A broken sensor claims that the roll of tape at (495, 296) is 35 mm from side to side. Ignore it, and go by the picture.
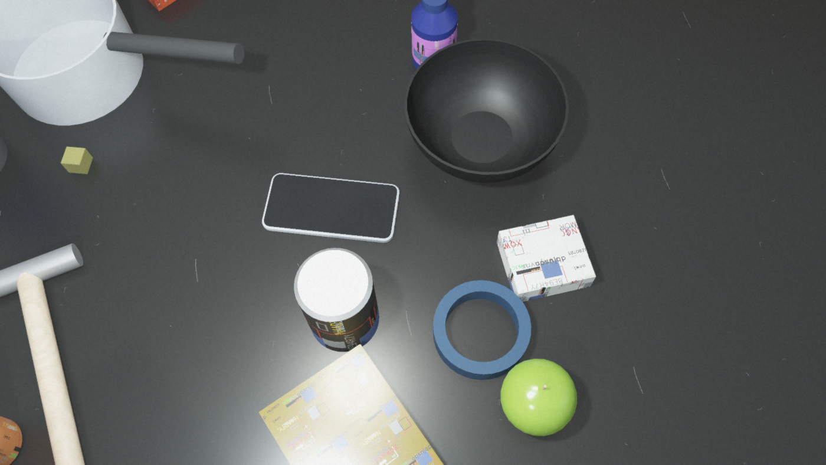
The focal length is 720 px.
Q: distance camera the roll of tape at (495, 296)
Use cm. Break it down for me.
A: Real span ~ 10.0 cm
Edge pixels: (433, 330), (530, 330)
Span in the image = 530 - 433 = 97 px
Depth = focal length * real span / span in the image = 720 * 10.0 / 97 = 74.2 cm
